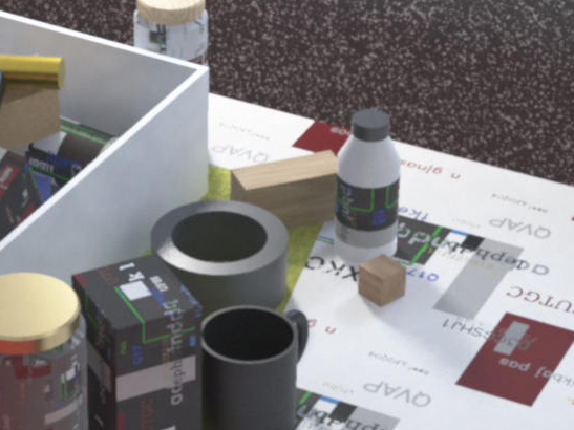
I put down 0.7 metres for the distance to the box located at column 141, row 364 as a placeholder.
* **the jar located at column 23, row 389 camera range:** 1.6 metres
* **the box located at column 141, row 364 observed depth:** 1.6 metres
